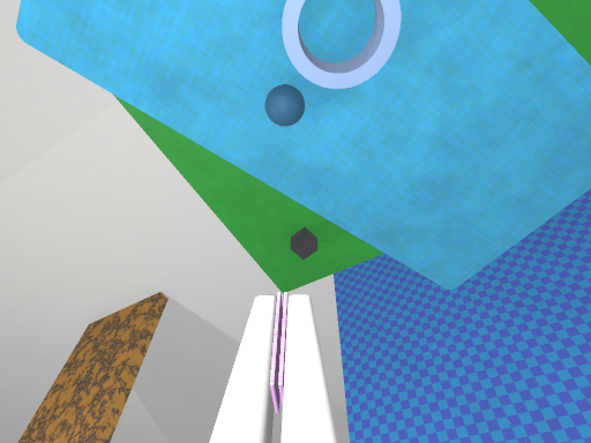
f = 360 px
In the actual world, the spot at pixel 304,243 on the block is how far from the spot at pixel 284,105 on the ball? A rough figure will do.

19 centimeters

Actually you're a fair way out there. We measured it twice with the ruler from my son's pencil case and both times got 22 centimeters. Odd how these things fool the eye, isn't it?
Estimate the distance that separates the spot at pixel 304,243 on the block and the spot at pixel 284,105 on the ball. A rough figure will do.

22 centimeters

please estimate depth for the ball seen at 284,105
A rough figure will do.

41 centimeters

